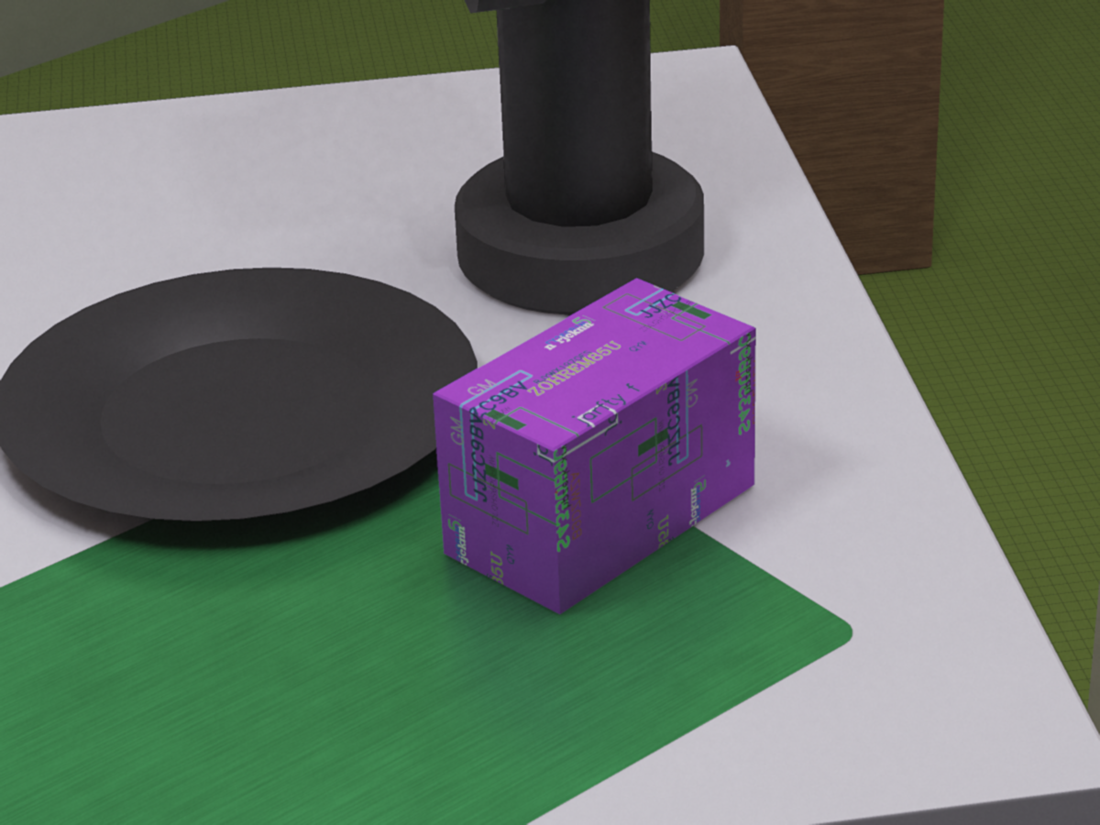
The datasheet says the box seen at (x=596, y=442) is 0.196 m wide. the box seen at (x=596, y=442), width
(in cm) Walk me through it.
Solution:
Physical size ≈ 19.6 cm (your figure)
So the width is 19.6 cm.
